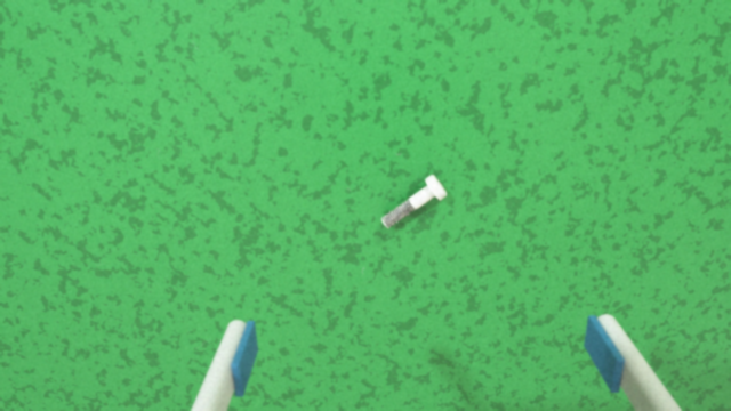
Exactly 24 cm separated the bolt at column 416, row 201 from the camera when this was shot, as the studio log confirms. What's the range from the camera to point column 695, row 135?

The scene depth at point column 695, row 135 is 23.7 cm.

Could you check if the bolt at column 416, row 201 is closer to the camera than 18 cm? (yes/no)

no

